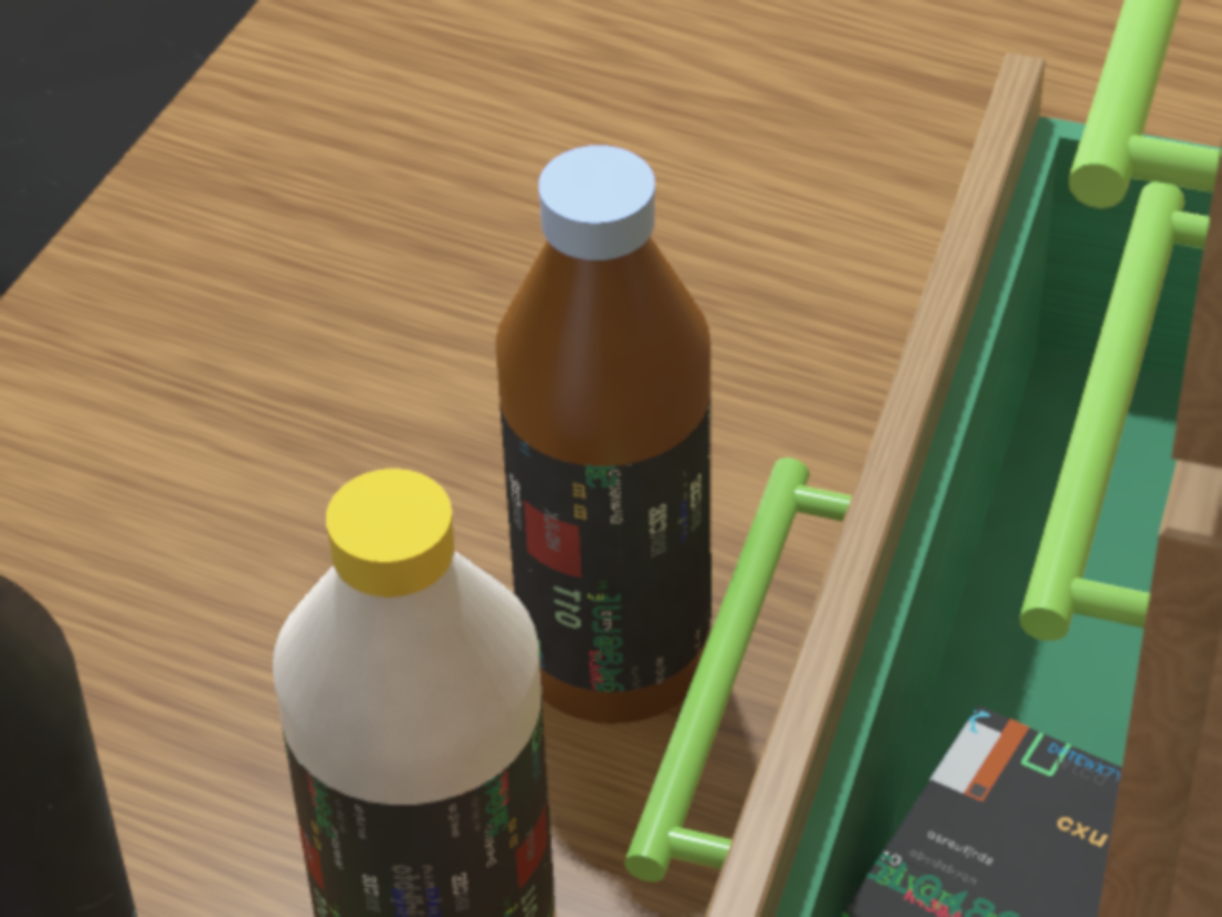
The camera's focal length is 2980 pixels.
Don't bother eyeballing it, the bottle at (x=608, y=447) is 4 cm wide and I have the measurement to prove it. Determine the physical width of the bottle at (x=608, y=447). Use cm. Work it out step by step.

Real span = 4.0 cm (as stated)
So the width is 4.0 cm.
